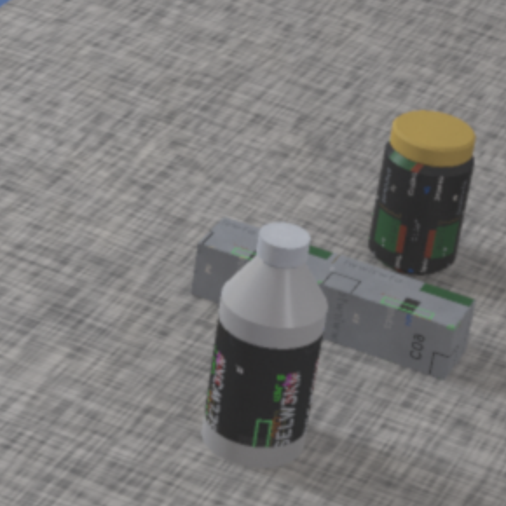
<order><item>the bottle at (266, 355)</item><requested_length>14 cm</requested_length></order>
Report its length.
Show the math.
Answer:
Distance from the camera ≈ 144.8 cm
Endpoints: (247, 464), (287, 223)
Apparent size = sqrt((287 - 247)^2 + (464 - 223)^2) = 244 px
Focal length ≈ 2440 px
Physical size = distance from the camera * apparent size / focal length = 144.8 * 244 / 2440 = 14.5 cm
